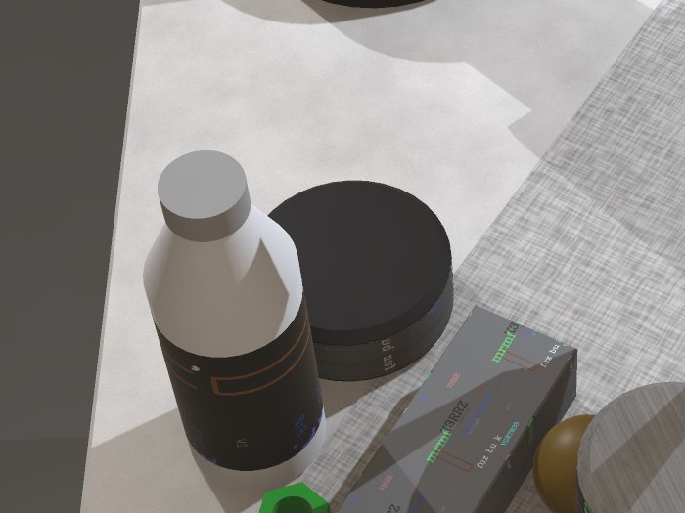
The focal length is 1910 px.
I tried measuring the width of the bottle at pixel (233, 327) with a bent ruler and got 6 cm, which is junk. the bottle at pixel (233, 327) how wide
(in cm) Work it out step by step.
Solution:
Distance: about 68.7 cm
Edges: (157, 333), (306, 306)
Apparent span = sqrt((306 - 157)^2 + (333 - 306)^2) = 151 px
Physical span = distance * apparent span / focal length = 68.7 * 151 / 1910 = 5.4 cm
